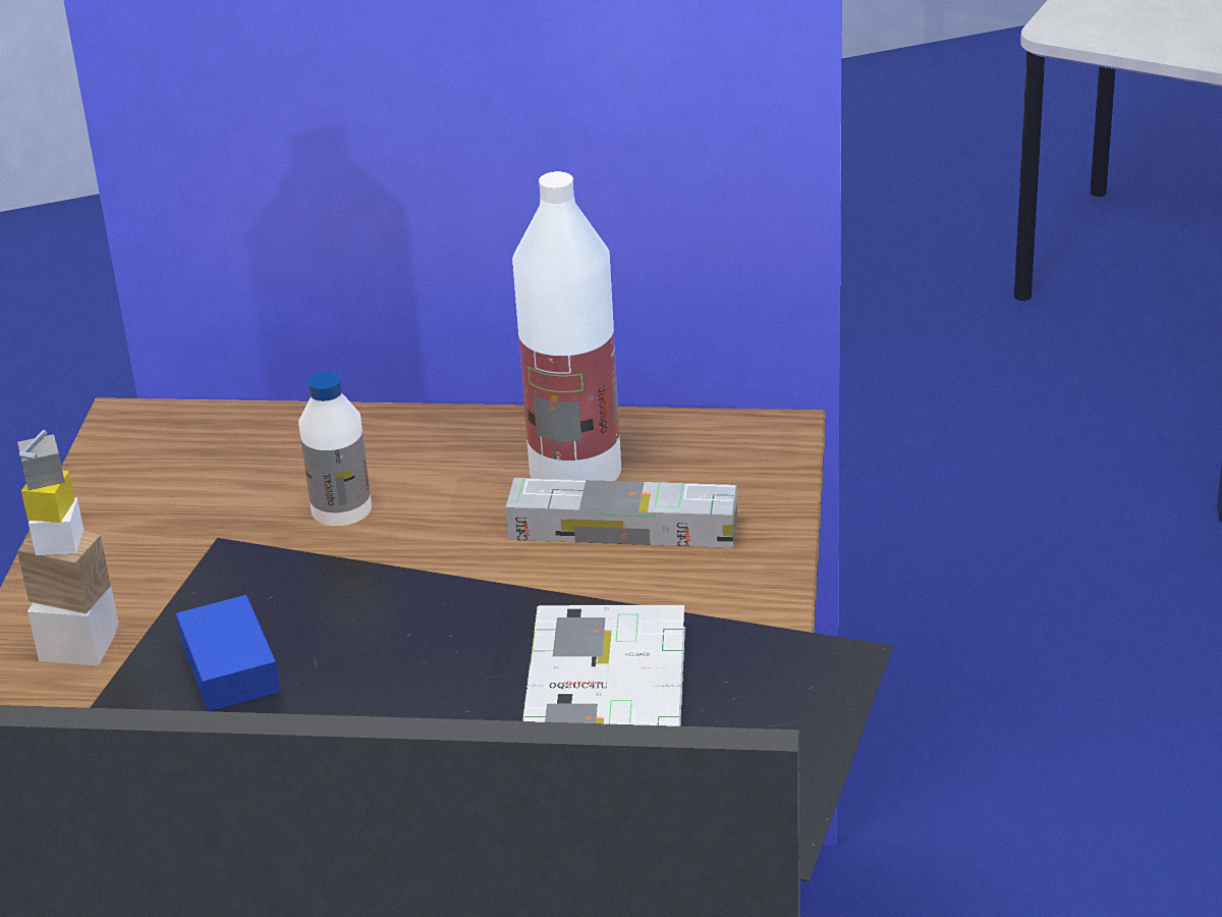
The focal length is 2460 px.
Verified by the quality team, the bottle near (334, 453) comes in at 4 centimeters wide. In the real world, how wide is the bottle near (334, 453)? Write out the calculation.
Physical span ≈ 4.0 cm (as stated)
No estimate is needed, so the answer is 4.0 cm.
